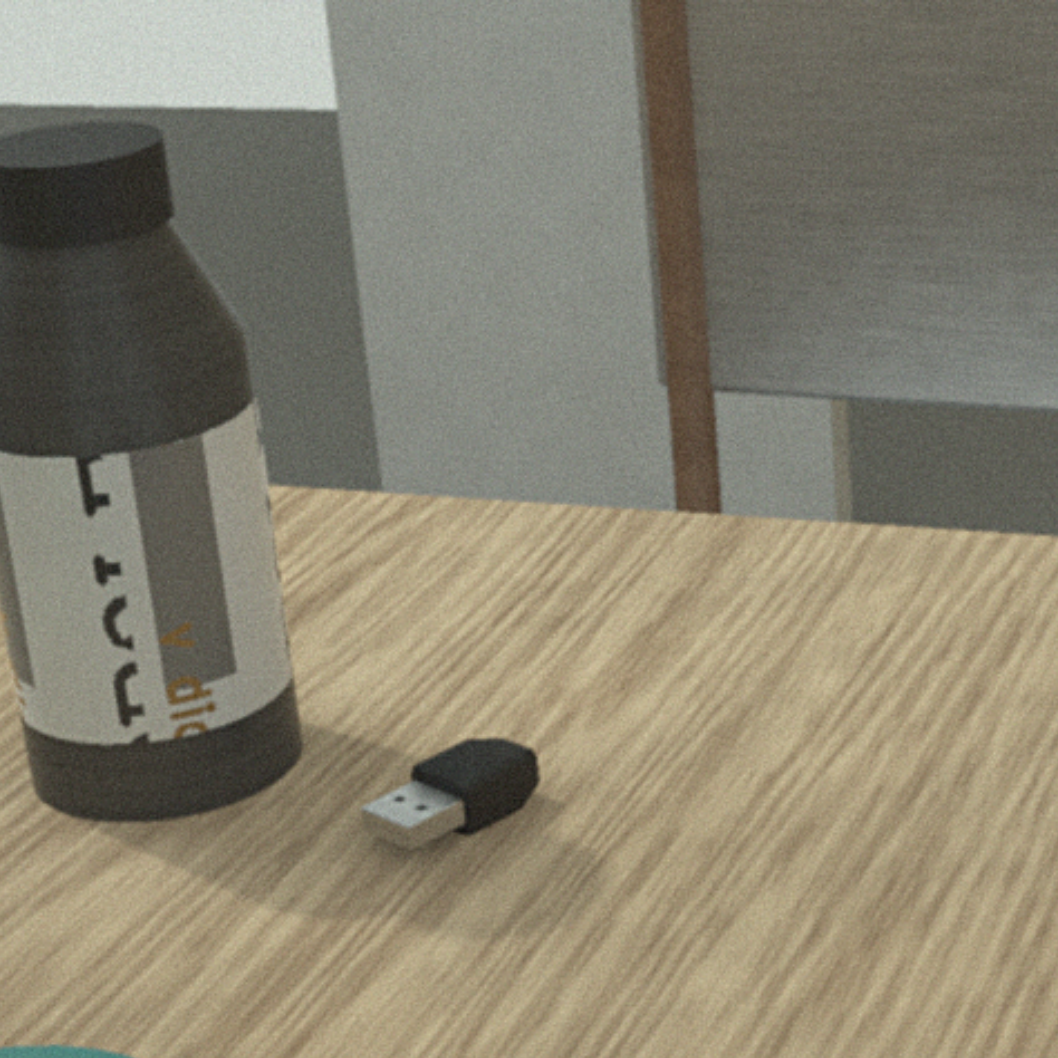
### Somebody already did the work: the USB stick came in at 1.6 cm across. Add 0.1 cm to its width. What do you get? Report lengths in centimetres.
Going by the figure you gave, it's 1.7 cm.

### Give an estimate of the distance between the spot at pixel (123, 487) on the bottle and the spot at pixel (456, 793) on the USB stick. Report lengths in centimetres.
Straight line: 8.1 cm.

